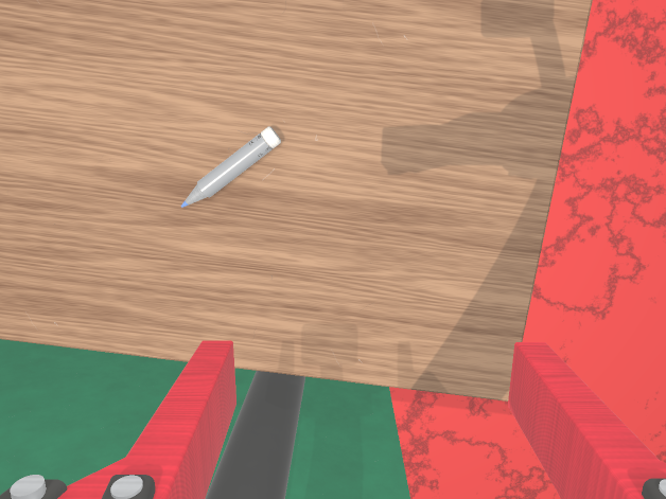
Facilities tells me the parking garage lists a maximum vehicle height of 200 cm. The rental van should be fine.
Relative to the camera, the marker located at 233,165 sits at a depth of 37.9 cm.
